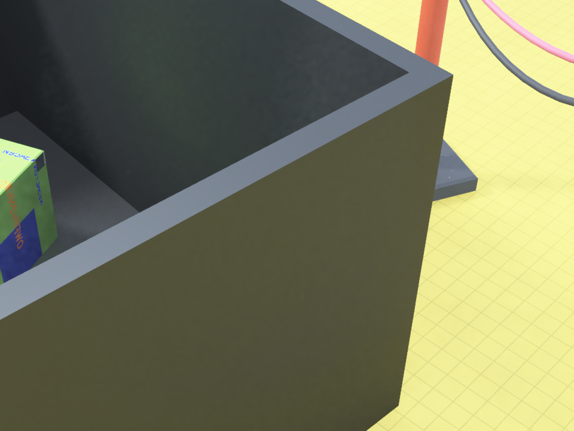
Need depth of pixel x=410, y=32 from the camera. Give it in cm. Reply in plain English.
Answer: The depth at pixel x=410, y=32 is 87.2 centimeters.
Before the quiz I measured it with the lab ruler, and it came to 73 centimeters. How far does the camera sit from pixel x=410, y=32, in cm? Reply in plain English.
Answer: Pixel x=410, y=32 sits 73 centimeters from the camera.
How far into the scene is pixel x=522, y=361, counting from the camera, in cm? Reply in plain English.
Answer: Relative to the camera, pixel x=522, y=361 sits at a depth of 48.8 centimeters.
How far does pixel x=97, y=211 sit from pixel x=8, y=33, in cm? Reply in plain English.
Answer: The distance from pixel x=8, y=33 to pixel x=97, y=211 is 12.6 centimeters.
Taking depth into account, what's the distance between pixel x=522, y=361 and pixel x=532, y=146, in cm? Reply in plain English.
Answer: The direct distance between pixel x=522, y=361 and pixel x=532, y=146 works out to 18.4 centimeters.
